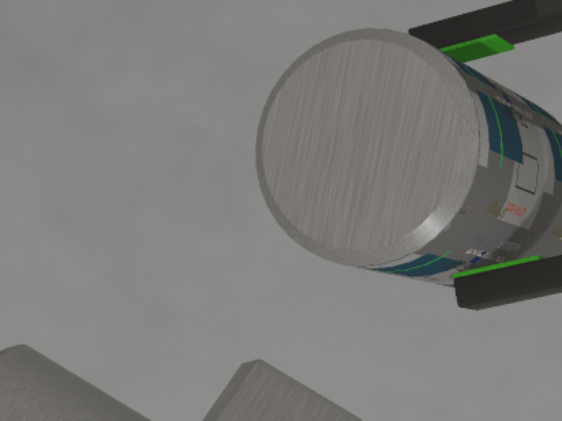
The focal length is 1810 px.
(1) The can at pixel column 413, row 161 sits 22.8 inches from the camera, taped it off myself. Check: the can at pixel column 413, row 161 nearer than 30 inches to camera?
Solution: Yes.
